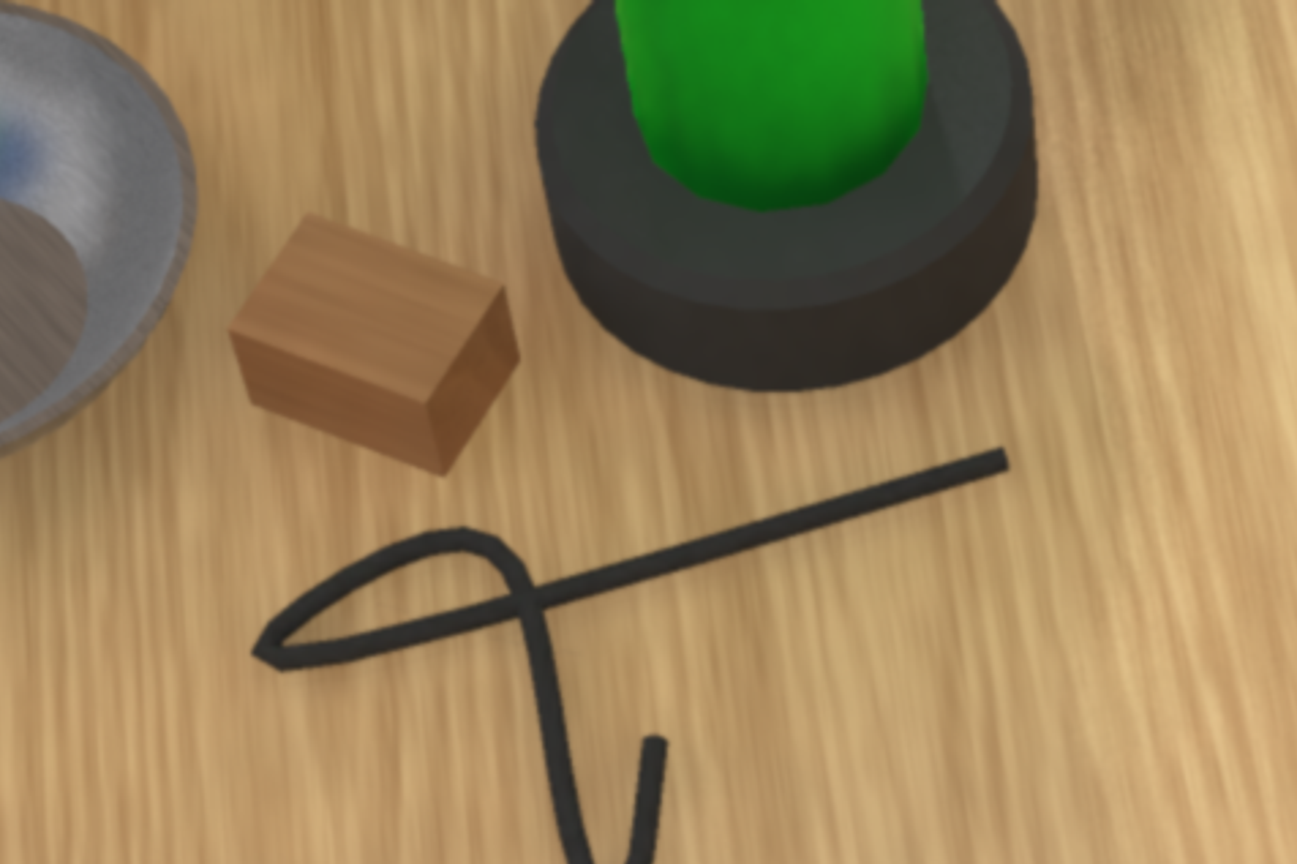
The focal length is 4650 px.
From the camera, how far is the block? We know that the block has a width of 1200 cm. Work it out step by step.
1200 cm can't be right, so I'll go by the picture.
Real span ~ 5.2 cm
Opposite edges: (251, 295), (501, 391)
Apparent span = sqrt((501 - 251)**2 + (391 - 295)**2) = 268 px
Distance = focal length * real span / apparent span = 4650 * 5.2 / 268 = 90.2 cm
